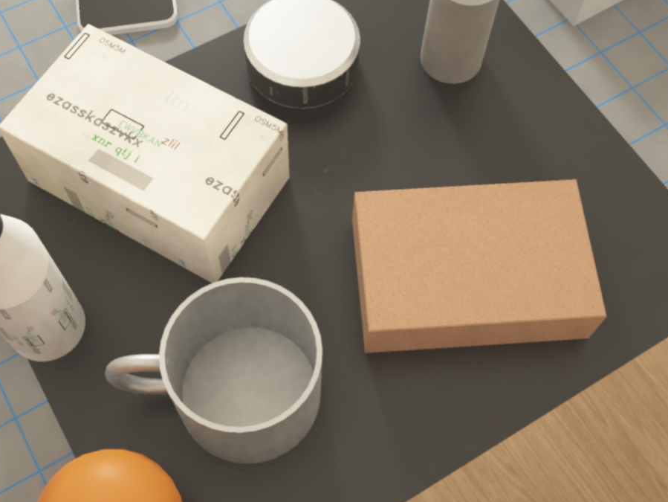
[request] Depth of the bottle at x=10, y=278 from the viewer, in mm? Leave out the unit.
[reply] 471
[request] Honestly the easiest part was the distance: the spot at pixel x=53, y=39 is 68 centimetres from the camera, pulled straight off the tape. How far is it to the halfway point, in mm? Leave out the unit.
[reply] 340
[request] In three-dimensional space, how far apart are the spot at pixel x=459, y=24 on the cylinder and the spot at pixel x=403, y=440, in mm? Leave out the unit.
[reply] 282
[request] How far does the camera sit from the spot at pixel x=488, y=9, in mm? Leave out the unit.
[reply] 601
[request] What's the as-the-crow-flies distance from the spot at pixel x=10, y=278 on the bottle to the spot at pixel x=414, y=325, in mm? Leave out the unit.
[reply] 235
